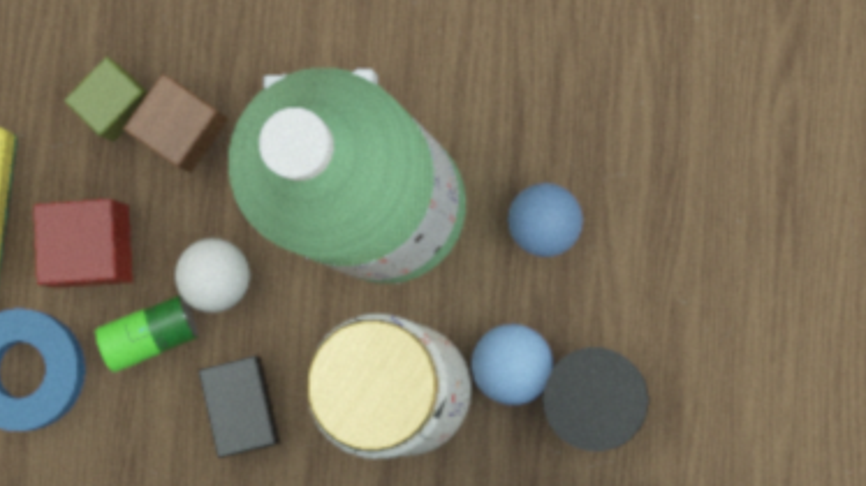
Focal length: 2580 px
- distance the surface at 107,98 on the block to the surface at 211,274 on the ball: 11 centimetres.
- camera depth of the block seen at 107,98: 142 centimetres.
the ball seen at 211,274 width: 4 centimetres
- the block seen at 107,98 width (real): 4 centimetres.
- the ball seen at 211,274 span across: 4 centimetres.
